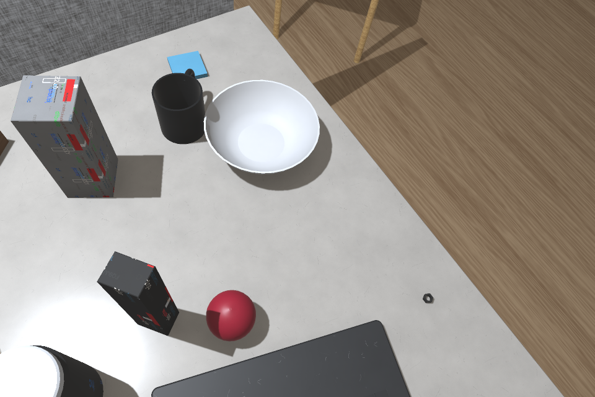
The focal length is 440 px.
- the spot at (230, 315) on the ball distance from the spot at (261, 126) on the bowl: 35.3 cm
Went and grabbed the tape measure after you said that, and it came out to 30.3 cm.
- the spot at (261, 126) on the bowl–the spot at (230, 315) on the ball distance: 30.3 cm
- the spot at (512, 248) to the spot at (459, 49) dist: 86.1 cm
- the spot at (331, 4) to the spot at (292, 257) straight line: 153.4 cm
